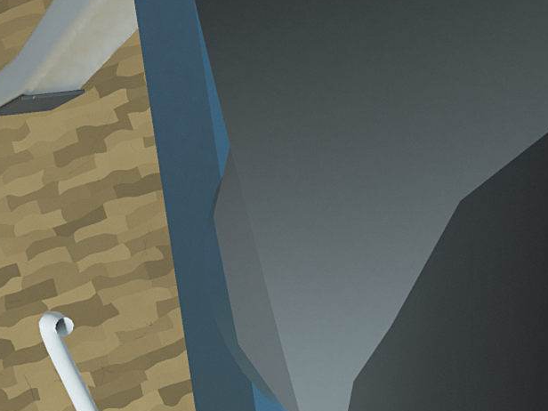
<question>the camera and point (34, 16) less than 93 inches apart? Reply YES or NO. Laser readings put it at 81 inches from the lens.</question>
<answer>YES</answer>
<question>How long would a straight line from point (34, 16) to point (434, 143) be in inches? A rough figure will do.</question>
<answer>67 inches</answer>
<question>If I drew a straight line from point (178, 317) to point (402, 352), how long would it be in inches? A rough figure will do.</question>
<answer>62 inches</answer>
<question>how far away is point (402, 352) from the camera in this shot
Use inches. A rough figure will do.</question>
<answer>14 inches</answer>
